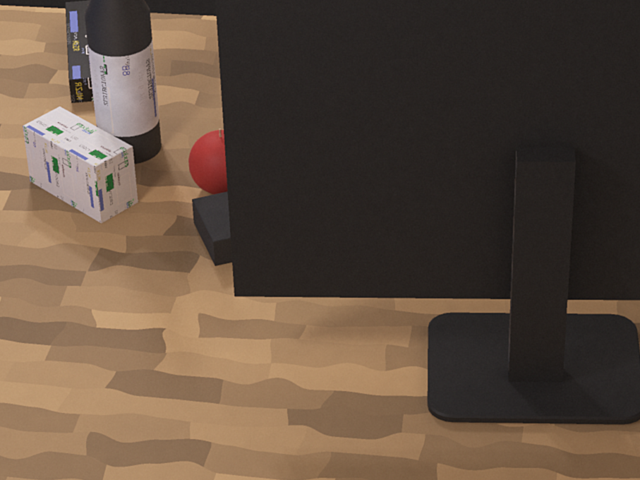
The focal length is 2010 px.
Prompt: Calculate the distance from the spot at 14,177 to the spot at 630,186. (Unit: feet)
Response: I'd say 2.6 feet.

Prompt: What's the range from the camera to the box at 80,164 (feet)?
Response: Roughly 7.5 feet from the viewpoint.

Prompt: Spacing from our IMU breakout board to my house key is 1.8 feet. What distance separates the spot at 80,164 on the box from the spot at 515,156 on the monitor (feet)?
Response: It's about 1.9 feet.

